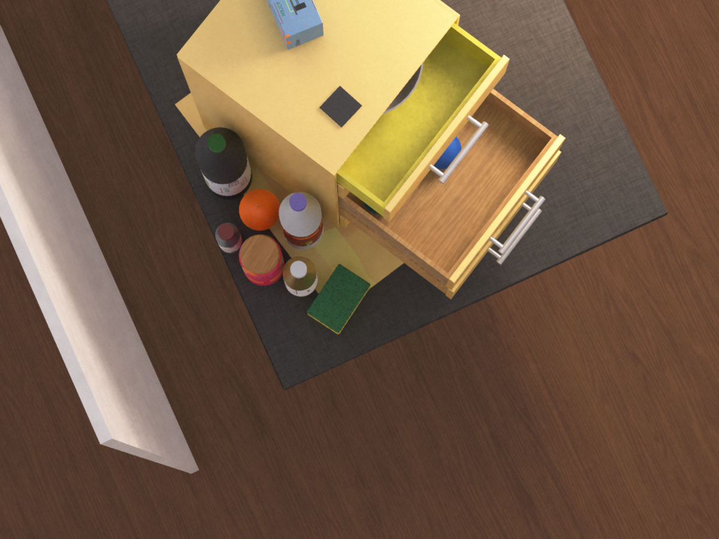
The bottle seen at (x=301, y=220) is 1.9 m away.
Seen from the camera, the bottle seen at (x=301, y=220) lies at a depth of 1.9 m.
